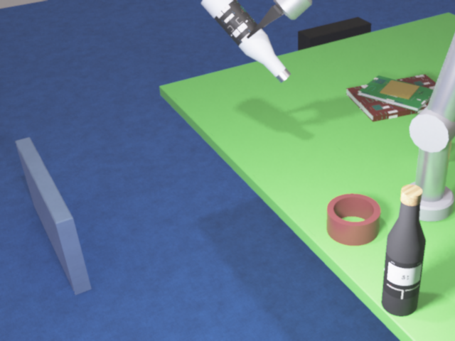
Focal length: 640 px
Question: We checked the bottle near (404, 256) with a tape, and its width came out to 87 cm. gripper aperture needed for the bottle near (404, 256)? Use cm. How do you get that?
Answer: 87 cm can't be right, so I'll go by the picture.
Distance from the camera ≈ 97.2 cm
Edge pixels: (386, 248), (423, 252)
Size in pixels = √((423 − 386)² + (252 − 248)²) = 37 px
Actual size = distance from the camera × size in pixels ÷ focal length = 97.2 × 37 ÷ 640 = 5.6 cm
